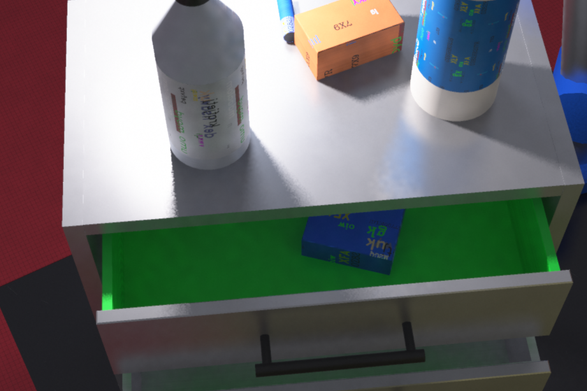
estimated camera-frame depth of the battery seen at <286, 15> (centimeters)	97
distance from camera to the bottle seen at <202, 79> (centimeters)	80
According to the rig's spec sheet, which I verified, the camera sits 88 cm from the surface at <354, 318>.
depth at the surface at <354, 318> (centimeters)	88
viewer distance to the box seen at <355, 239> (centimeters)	96
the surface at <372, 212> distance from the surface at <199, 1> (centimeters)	30
